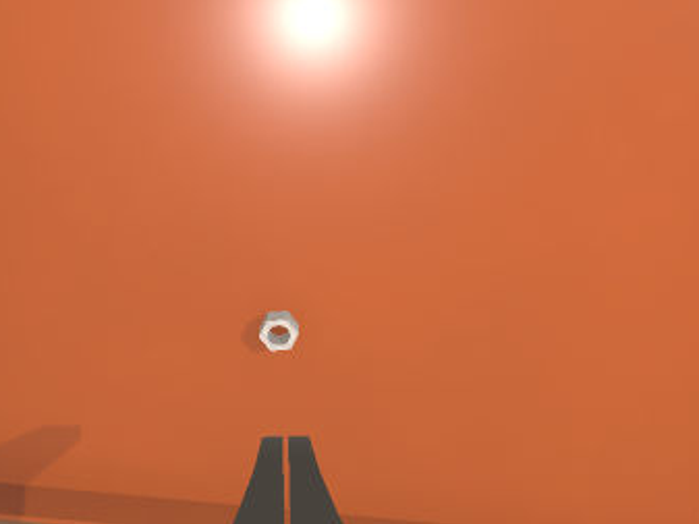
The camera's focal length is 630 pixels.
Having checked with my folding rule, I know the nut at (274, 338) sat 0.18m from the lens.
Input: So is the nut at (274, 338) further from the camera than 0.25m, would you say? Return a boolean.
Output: false
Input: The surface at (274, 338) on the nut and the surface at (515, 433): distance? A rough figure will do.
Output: 0.08m
